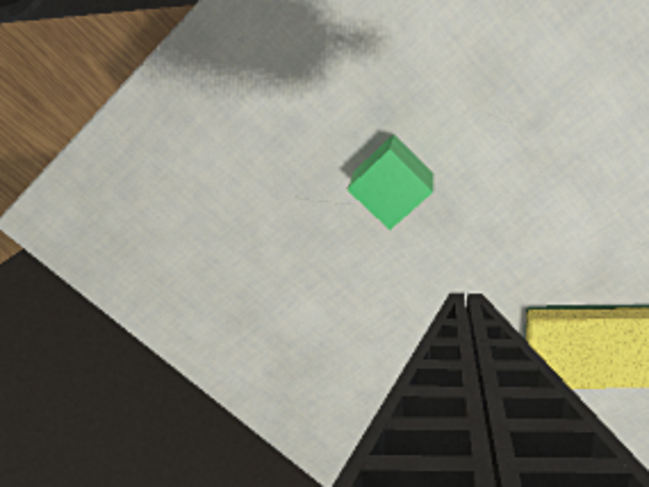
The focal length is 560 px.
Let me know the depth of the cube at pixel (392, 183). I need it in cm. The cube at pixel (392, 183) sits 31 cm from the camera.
31 cm

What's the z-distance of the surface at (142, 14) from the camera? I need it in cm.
94.7 cm

